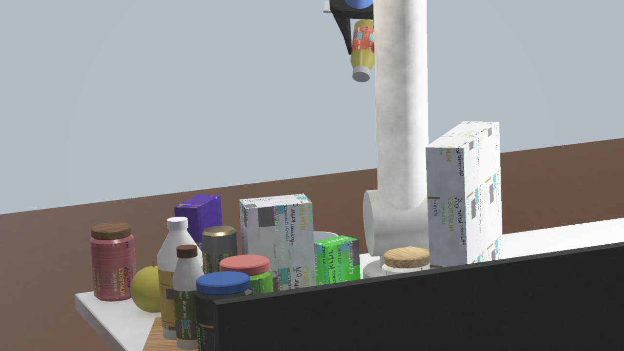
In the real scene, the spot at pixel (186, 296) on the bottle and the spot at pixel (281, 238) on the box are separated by 0.7 ft, point to point.
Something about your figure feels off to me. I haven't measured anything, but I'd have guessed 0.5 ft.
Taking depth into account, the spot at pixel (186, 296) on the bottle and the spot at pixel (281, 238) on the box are 0.7 ft apart.
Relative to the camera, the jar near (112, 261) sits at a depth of 9.6 ft.
